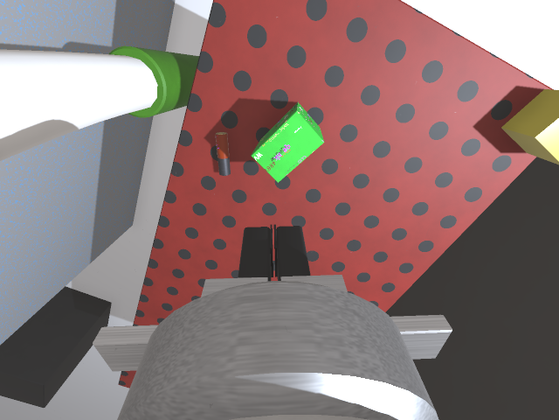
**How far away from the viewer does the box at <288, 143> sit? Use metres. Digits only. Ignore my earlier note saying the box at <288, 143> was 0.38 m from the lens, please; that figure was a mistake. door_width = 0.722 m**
0.31

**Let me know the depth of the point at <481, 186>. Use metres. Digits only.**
0.41

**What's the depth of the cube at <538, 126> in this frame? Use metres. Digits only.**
0.318

